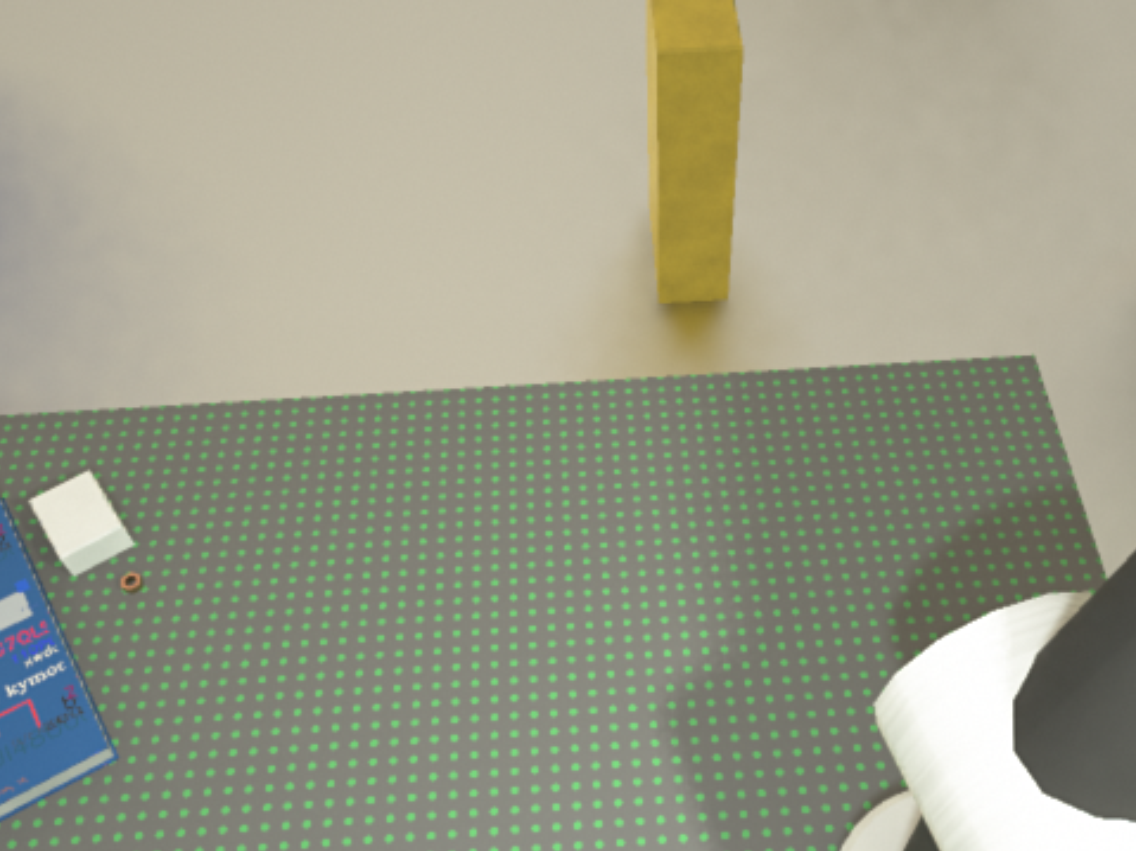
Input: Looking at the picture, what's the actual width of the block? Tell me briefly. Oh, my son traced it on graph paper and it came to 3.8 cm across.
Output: The span of the block from edge to edge is 3.8 cm.
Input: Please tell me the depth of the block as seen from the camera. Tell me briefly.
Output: Relative to the camera, the block sits at a depth of 68.9 cm.
